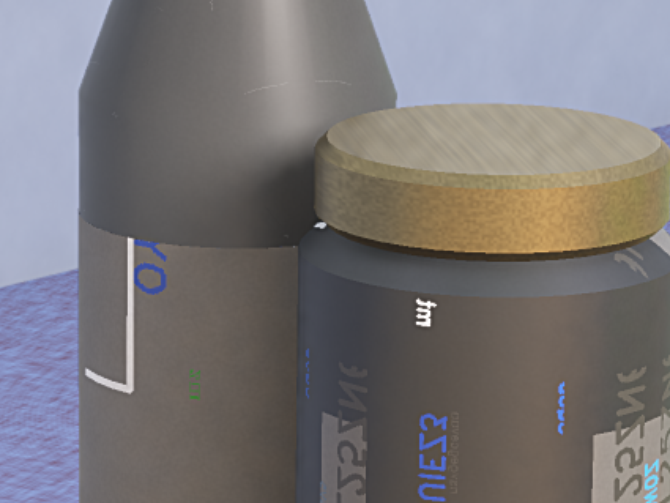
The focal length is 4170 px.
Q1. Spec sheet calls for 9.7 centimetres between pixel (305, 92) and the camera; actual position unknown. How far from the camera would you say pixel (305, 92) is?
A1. I'd say 76 centimetres.

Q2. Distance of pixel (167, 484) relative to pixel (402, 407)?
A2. Around 8.1 centimetres.

